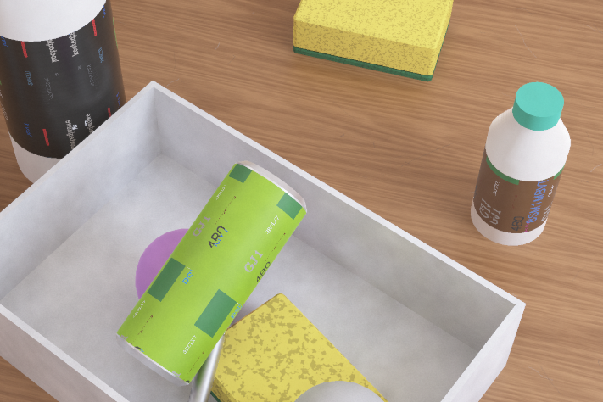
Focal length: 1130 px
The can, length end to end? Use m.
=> Approx. 0.133 m
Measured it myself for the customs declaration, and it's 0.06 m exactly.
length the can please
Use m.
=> 0.06 m
